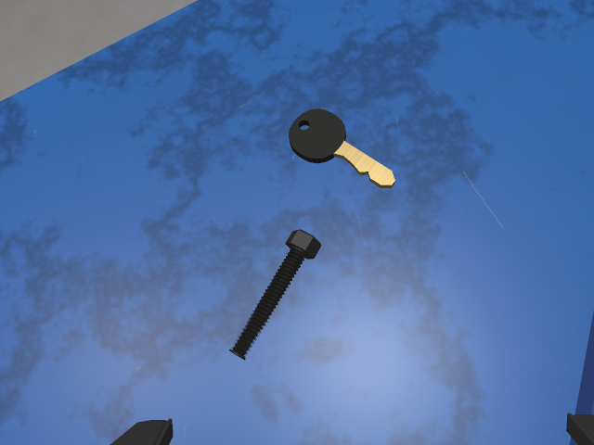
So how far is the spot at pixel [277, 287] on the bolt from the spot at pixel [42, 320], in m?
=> About 0.08 m.
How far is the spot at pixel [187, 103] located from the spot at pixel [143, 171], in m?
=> About 0.032 m.
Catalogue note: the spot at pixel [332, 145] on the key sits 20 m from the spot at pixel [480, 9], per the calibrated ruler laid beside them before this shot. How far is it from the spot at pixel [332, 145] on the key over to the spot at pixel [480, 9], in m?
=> About 0.082 m, going by the photo. Is 20 m a typo?
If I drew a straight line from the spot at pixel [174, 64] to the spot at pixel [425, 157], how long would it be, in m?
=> About 0.104 m.
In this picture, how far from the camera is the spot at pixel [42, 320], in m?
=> About 0.178 m.
